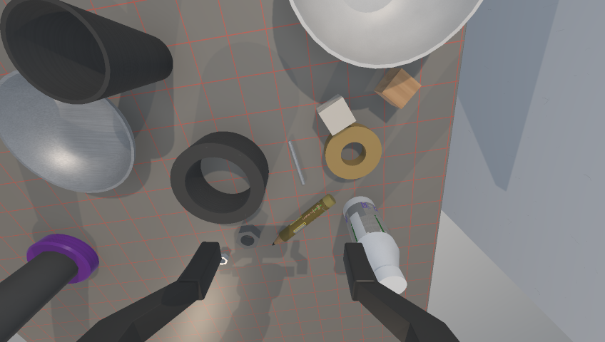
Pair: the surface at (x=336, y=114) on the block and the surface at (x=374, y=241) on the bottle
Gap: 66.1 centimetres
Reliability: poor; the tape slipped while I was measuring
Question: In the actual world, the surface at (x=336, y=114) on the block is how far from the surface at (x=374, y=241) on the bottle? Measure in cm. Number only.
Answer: 14.8

